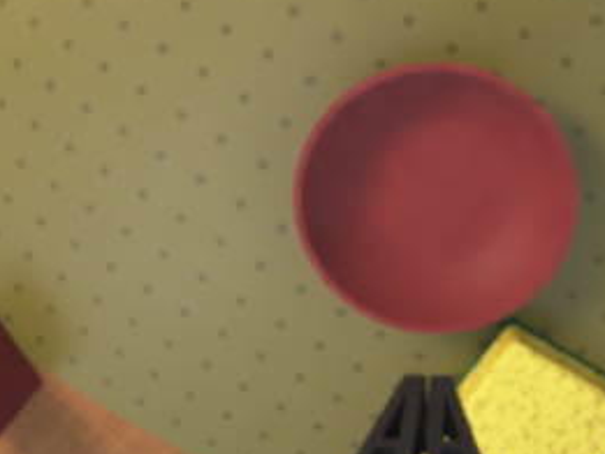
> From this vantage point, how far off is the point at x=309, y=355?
32 cm
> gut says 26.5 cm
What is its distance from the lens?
32 cm
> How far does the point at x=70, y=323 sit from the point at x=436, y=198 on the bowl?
18.6 cm
